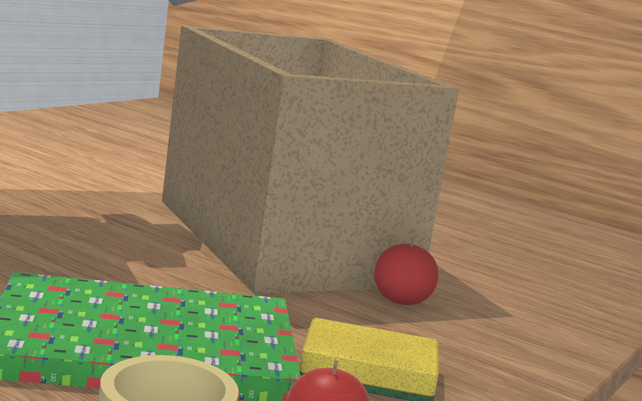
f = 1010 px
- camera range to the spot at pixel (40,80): 171.2 inches.
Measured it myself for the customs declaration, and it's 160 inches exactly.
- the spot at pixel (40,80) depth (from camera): 160 inches.
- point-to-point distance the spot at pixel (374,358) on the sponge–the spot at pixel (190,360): 6.3 inches.
